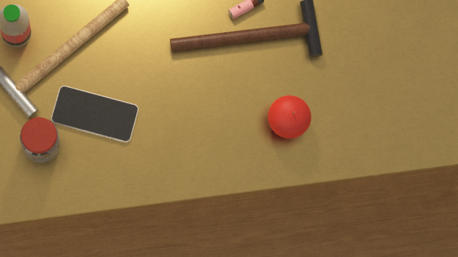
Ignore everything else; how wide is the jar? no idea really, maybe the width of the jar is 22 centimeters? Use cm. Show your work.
Distance ≈ 201.2 cm
Endpoints: (21, 144), (58, 135)
Apparent size = √((58 - 21)² + (144 - 135)²) = 38 px
Focal length ≈ 1130 px
Real size = distance · apparent size / focal length = 201.2 · 38 / 1130 = 6.8 cm
